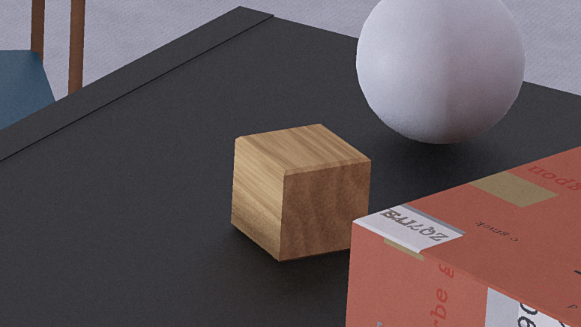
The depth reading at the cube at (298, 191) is 1031 millimeters.
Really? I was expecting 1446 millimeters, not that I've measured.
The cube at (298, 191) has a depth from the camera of 1031 millimeters.
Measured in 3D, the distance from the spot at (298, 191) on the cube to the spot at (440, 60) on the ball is 94 millimeters.
